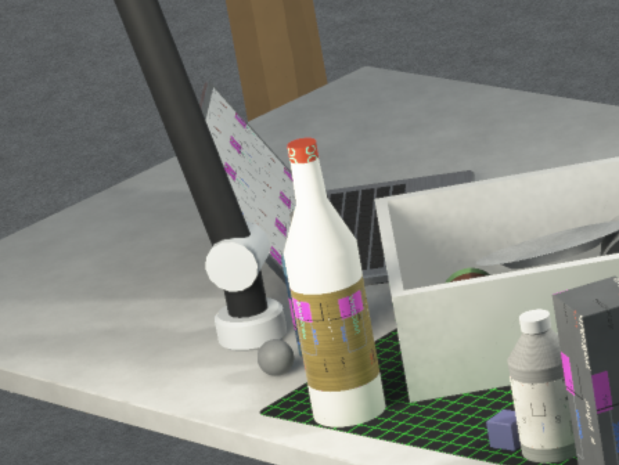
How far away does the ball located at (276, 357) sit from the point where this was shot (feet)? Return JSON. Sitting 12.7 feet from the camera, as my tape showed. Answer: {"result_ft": 12.7}
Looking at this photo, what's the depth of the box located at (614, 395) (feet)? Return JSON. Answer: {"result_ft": 11.1}
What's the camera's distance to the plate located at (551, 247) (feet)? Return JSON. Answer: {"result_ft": 13}
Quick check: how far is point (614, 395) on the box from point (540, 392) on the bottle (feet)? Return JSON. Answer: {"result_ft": 0.5}
